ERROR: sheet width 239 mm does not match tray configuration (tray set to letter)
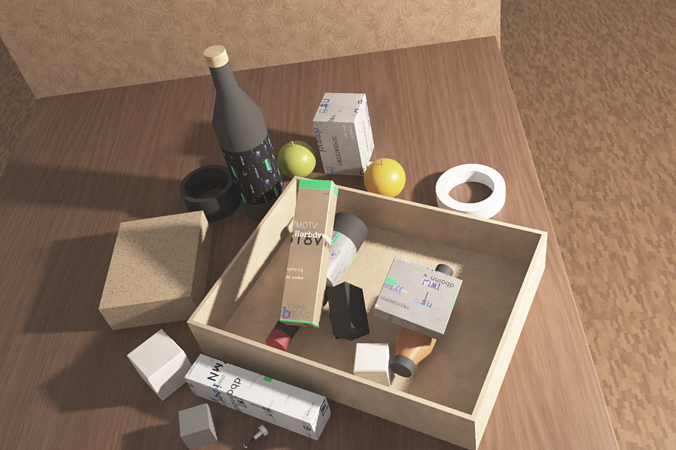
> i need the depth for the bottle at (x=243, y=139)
1021 mm.
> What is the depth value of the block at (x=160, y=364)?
903 mm.
